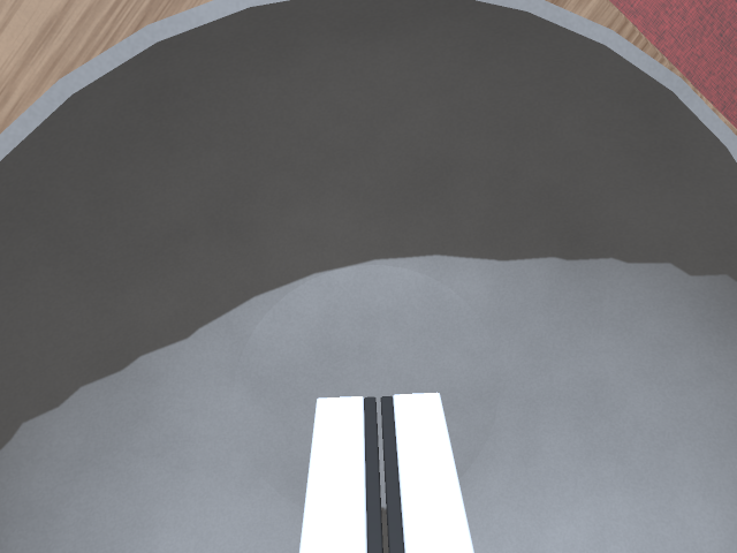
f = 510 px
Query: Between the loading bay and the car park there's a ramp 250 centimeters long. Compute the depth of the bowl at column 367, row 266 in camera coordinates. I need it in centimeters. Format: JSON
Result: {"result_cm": 14.6}
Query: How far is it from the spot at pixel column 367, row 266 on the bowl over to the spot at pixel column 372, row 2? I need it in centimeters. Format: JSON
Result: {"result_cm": 7.1}
